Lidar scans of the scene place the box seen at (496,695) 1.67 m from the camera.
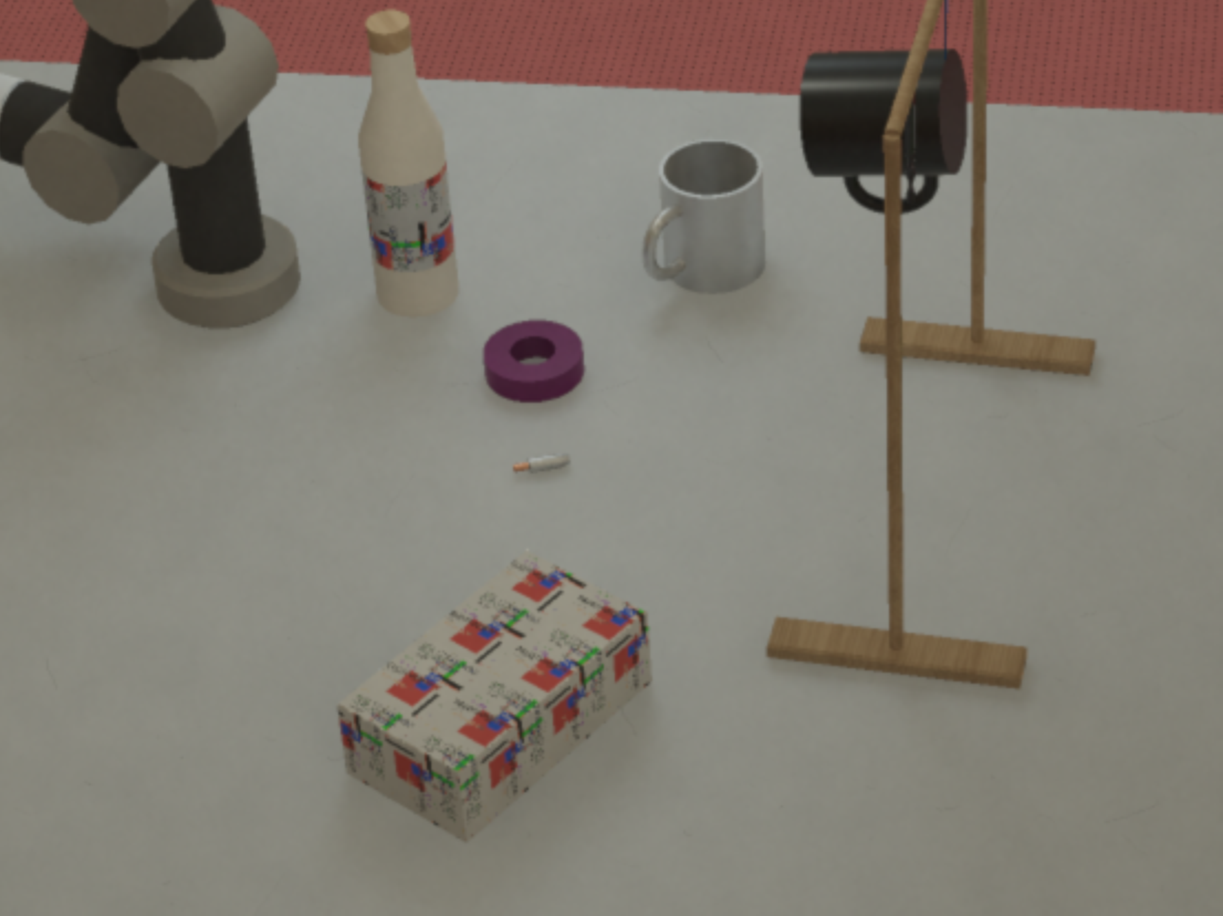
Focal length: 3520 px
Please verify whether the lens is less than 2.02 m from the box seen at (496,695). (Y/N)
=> Y
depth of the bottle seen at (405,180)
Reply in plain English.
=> That's 1.93 m.
